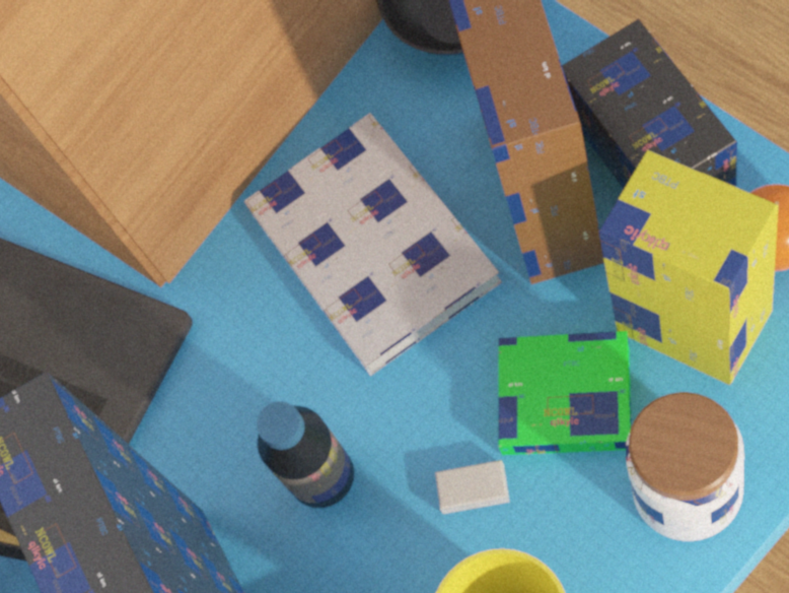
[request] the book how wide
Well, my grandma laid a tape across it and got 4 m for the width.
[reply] That 4 m doesn't fit this picture. I'd estimate 0.12 m.
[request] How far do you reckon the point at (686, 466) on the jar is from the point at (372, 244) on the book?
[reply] about 0.33 m
